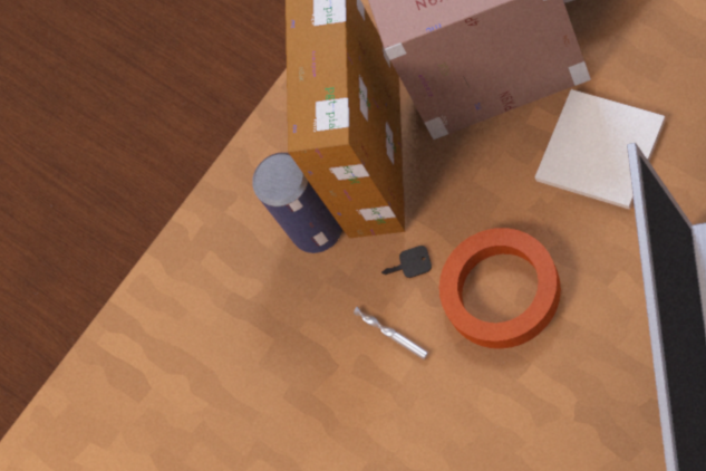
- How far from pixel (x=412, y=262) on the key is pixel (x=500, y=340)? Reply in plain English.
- Close to 13 cm.
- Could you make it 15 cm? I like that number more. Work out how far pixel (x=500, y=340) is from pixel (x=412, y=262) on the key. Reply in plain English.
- It comes to 13 cm.
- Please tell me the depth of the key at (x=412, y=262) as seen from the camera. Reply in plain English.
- 202 cm, roughly.
